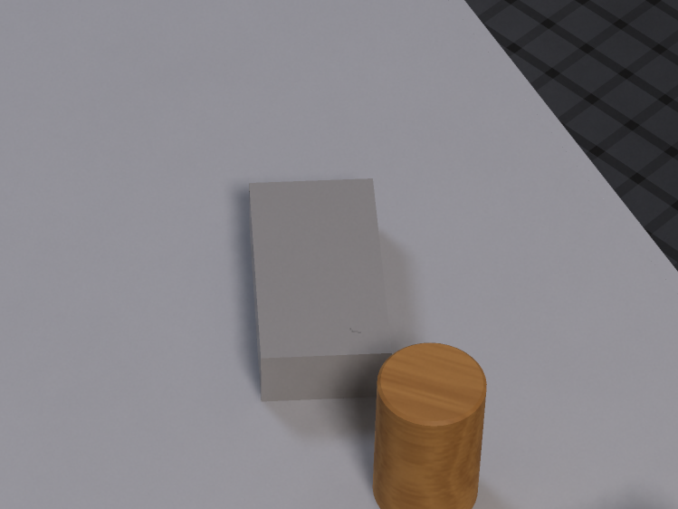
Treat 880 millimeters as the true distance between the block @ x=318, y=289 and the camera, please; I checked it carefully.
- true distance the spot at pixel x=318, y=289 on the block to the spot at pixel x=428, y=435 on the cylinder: 87 millimeters.
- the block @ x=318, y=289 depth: 880 millimeters.
